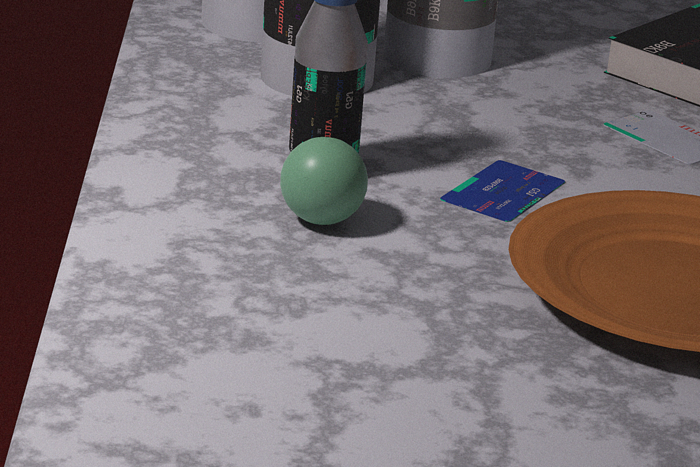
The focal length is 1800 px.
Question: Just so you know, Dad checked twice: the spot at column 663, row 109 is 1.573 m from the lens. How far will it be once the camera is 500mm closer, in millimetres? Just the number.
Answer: 1073

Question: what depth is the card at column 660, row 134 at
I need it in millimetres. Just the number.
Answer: 1519

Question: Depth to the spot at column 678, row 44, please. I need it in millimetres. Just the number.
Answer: 1627

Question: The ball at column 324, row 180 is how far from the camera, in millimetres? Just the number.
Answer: 1281

